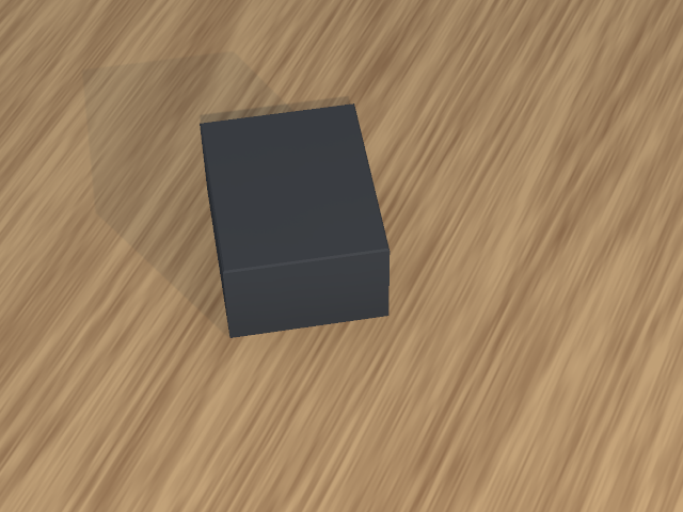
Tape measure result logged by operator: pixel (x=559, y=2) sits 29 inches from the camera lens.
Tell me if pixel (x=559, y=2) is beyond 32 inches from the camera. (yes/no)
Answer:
no
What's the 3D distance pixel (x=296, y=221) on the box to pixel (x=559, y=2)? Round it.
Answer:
8 inches
